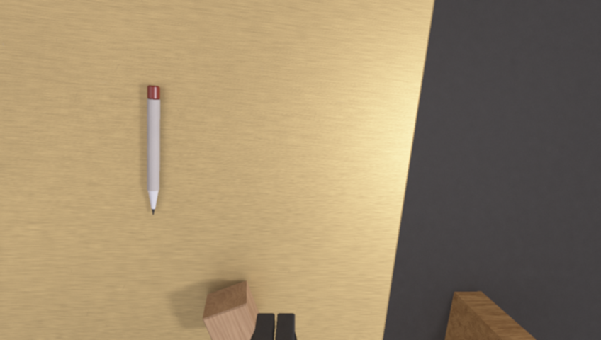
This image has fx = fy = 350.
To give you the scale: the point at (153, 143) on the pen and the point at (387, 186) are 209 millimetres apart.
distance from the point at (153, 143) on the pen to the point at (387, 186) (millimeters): 209
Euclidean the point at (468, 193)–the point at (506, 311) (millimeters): 600
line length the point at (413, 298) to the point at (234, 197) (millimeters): 1352
